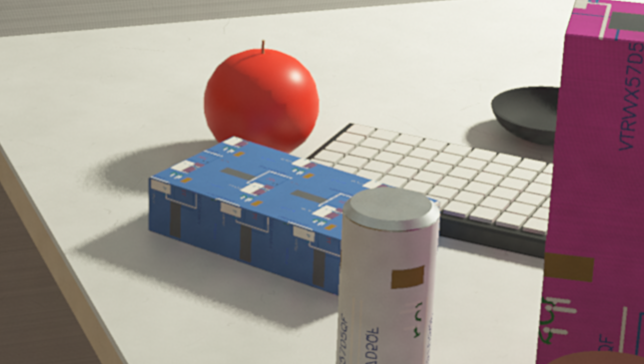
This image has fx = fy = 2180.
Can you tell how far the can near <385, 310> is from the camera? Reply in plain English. Around 1187 millimeters.
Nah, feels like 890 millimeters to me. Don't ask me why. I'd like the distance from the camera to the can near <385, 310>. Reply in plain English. 1187 millimeters, roughly.
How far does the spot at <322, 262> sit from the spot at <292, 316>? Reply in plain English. Around 46 millimeters, point to point.
